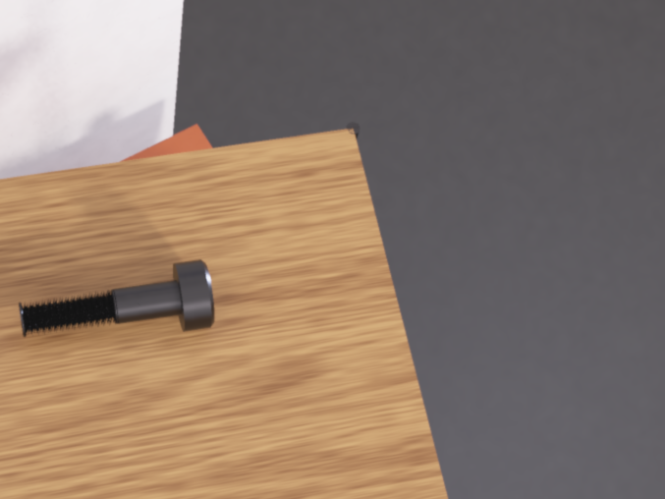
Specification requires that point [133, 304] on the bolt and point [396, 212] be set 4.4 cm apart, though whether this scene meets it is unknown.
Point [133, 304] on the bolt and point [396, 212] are 151 cm apart.
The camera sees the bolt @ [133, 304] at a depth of 84.6 cm.
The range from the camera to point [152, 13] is 143.5 cm.
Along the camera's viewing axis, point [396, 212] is 234 cm out.
